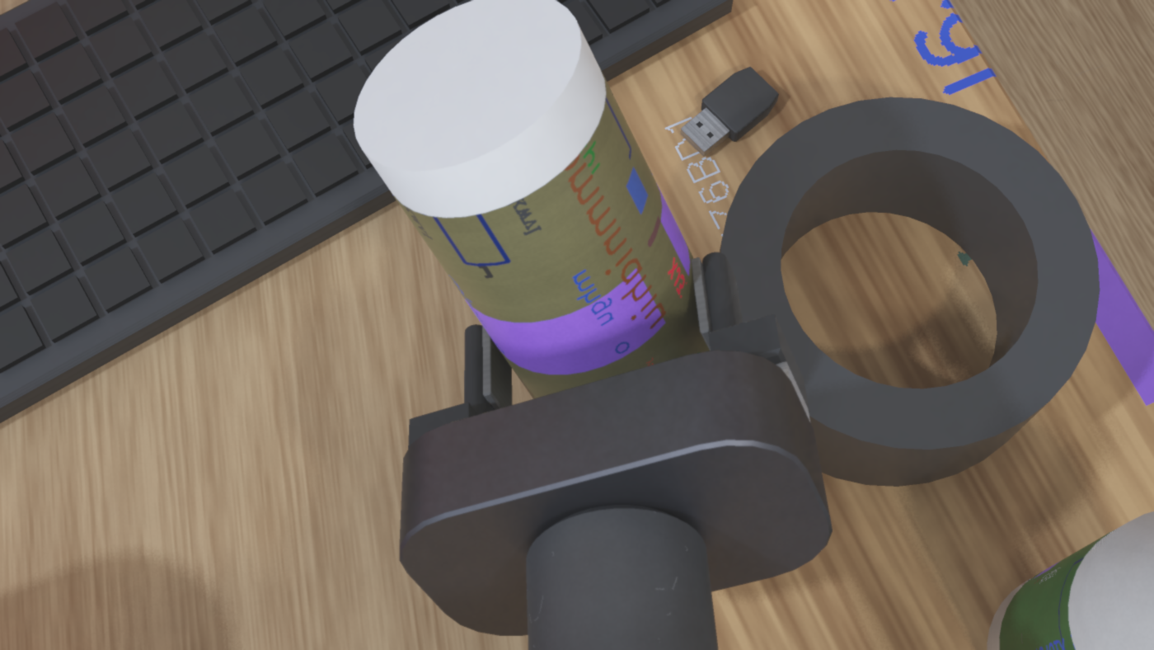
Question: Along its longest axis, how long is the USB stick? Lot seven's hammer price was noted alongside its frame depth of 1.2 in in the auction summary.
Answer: 1.3 in

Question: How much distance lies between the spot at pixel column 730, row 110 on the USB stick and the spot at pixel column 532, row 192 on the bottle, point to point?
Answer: 7.7 in

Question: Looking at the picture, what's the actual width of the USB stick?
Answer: 0.7 in

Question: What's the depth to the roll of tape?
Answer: 18.2 in

